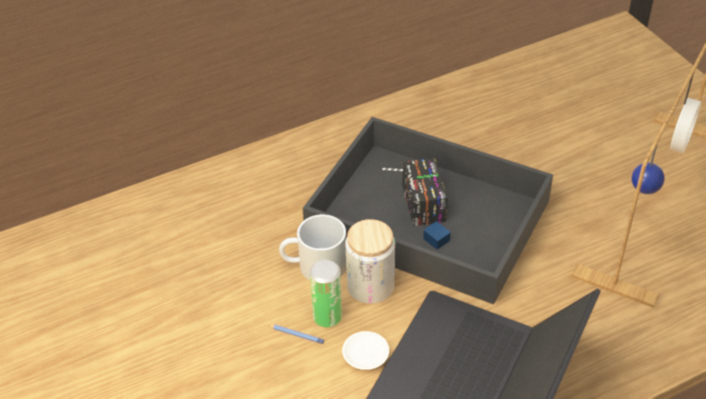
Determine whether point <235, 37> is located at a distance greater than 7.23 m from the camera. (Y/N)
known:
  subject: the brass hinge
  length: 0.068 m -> N.
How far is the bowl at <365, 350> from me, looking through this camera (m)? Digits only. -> 1.85
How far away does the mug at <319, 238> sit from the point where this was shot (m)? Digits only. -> 2
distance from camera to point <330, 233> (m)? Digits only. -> 1.99
